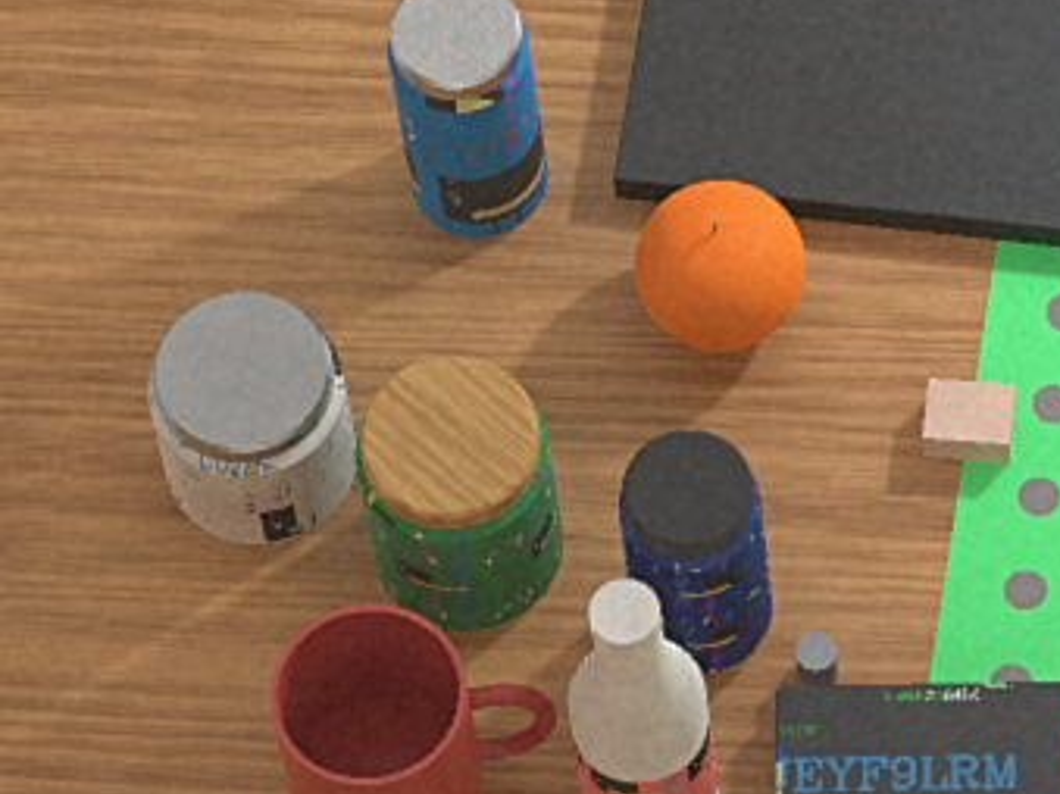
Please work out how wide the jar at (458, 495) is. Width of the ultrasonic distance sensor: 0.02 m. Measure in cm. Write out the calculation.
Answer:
Distance ≈ 393.6 cm
Opposite edges: (368, 511), (552, 475)
Apparent size = √((552 − 368)² + (511 − 475)²) = 187 px
Focal length ≈ 8890 px
Actual size = distance × apparent size ÷ focal length = 393.6 × 187 ÷ 8890 = 8.3 cm
